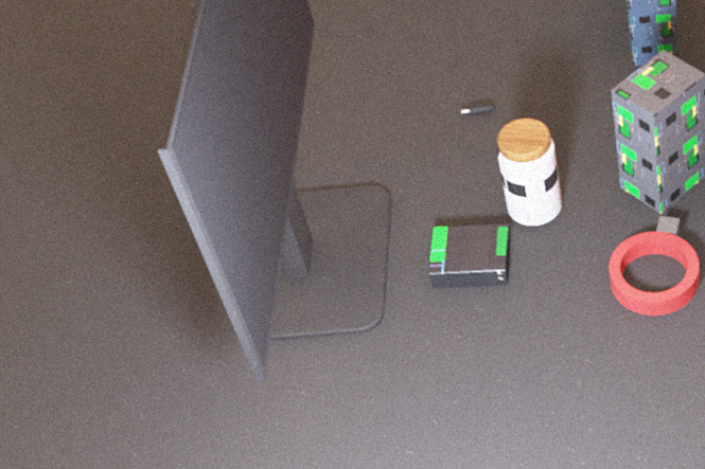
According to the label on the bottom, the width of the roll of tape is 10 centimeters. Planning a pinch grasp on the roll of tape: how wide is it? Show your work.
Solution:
Actual size = 10.0 cm (your figure)
There's nothing to calculate: the width is 10.0 cm.
